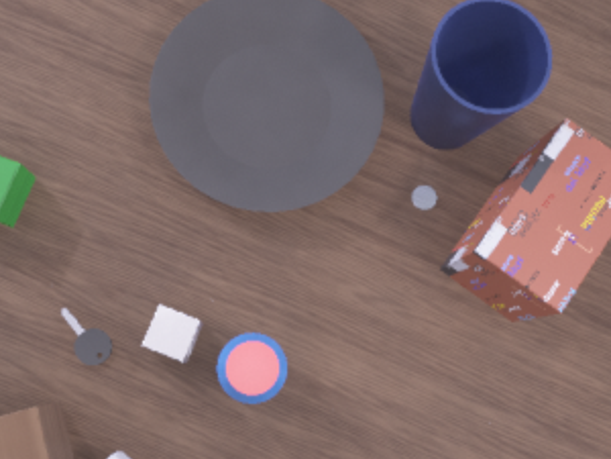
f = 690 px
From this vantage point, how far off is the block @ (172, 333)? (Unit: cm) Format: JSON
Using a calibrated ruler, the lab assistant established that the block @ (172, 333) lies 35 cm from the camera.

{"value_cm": 35}

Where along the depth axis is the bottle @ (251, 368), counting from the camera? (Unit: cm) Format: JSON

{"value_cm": 27.9}

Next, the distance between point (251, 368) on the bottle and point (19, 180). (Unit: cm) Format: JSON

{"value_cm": 17.2}

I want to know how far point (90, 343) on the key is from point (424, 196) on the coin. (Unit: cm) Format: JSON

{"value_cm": 20.1}

